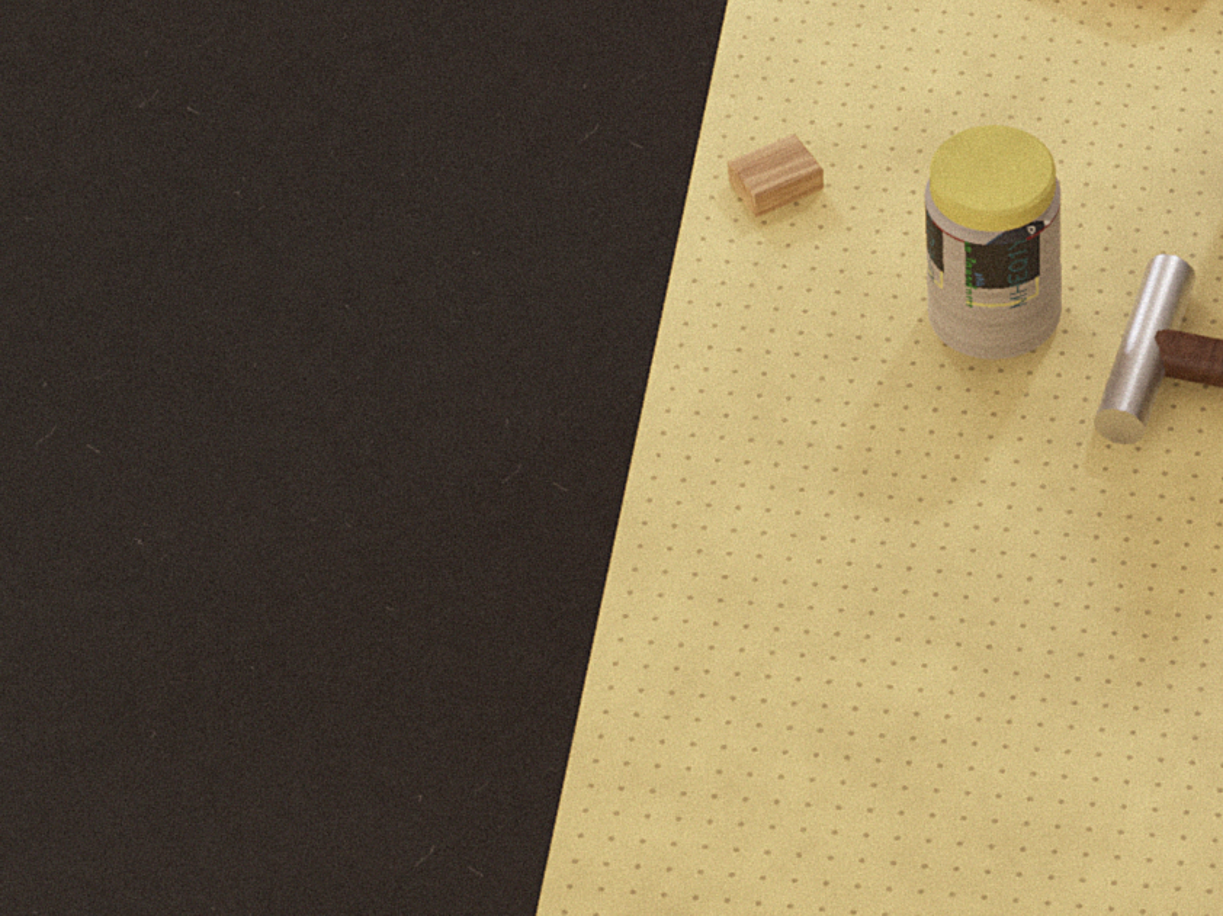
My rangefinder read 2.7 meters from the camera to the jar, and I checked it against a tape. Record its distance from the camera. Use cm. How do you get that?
Depth = 270.0 cm (your figure)
So the depth is 270.0 cm.
